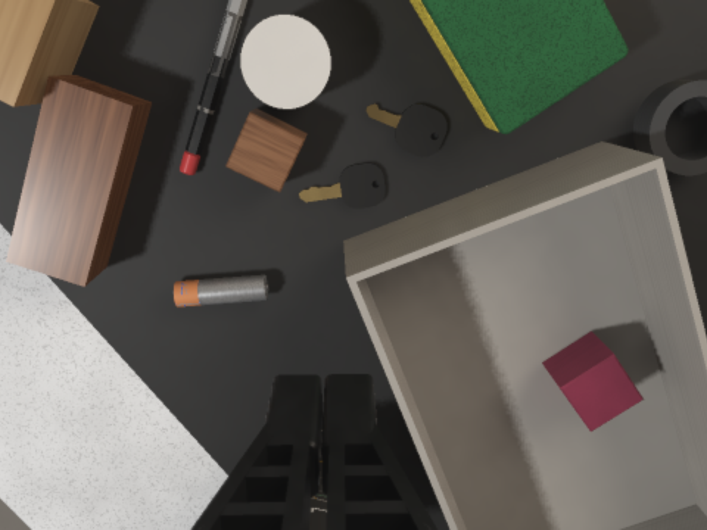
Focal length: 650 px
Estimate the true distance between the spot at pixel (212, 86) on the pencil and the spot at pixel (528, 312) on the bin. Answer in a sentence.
I get 21 centimetres.

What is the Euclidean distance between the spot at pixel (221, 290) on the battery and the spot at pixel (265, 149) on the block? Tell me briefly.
Around 8 centimetres.

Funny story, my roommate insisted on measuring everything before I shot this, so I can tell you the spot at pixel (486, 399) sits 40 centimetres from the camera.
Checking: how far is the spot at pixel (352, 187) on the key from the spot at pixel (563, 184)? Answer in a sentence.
I get 11 centimetres.

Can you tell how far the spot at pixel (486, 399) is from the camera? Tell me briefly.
40 centimetres from the camera.

